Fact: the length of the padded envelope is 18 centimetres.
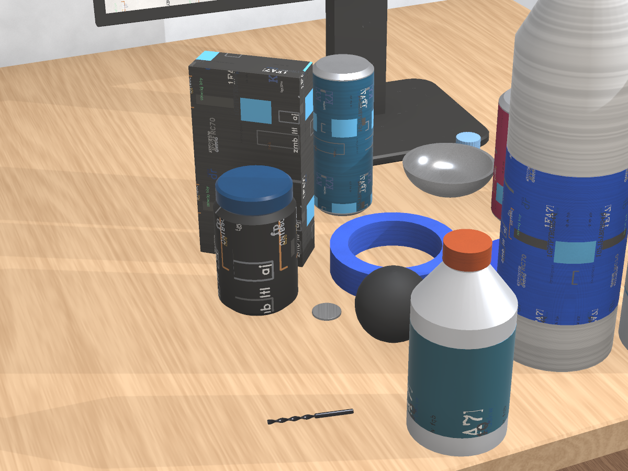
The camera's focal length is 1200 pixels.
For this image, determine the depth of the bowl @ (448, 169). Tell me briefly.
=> Roughly 112.4 centimetres.
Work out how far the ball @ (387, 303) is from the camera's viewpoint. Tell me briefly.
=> Maybe 85.5 centimetres.
